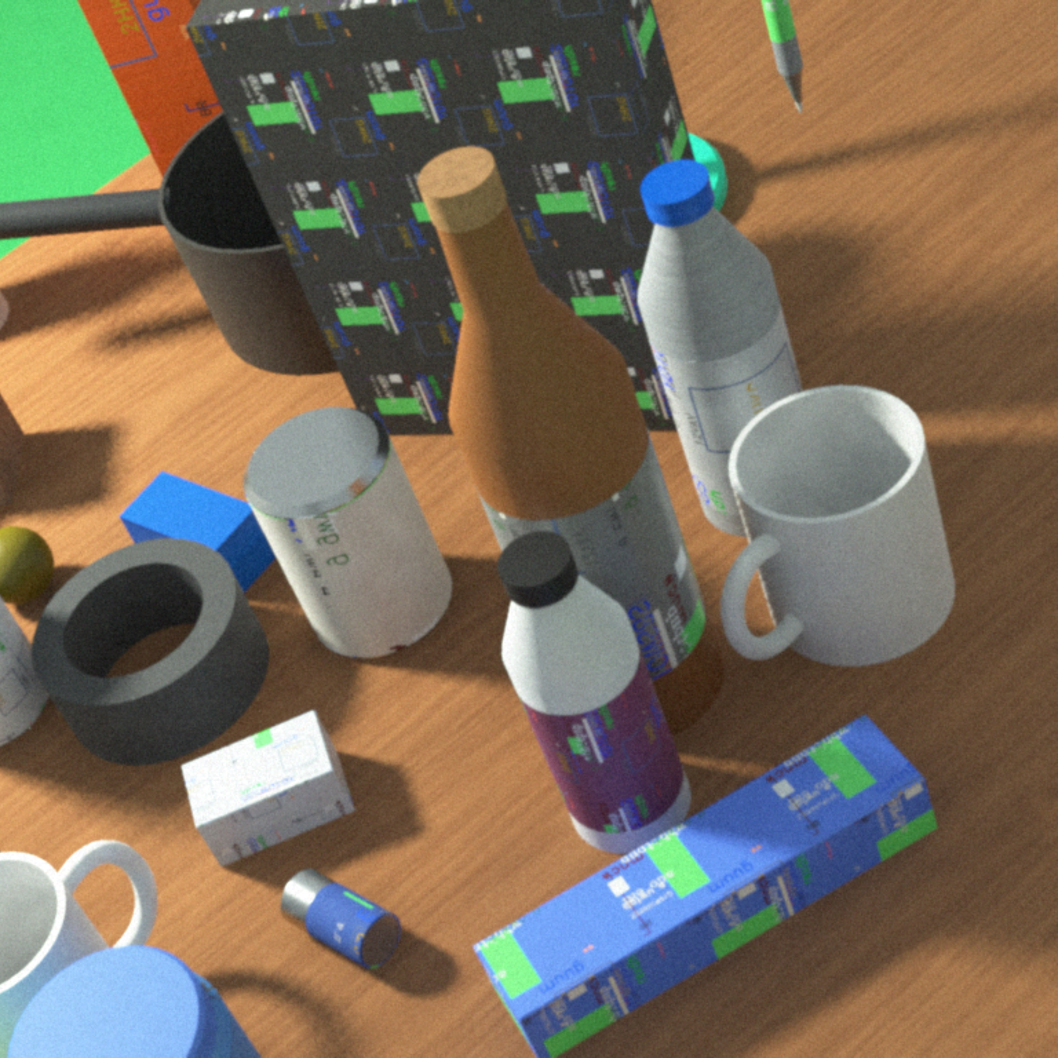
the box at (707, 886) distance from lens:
0.88 meters
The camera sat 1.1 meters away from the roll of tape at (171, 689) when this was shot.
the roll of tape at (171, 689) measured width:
0.11 meters
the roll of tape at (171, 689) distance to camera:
1.1 meters
